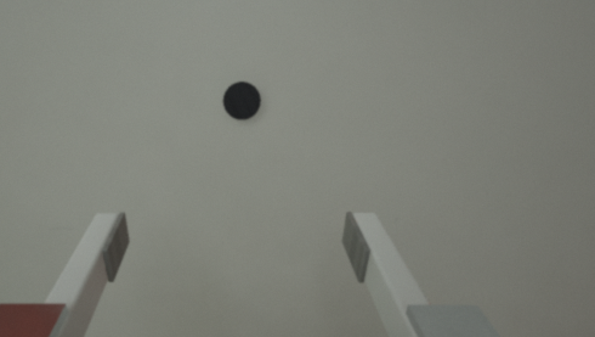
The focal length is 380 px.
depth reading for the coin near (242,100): 226 mm
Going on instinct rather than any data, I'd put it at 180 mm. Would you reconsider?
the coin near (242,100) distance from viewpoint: 226 mm
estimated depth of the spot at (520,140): 248 mm
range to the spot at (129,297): 248 mm
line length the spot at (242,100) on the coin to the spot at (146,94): 60 mm
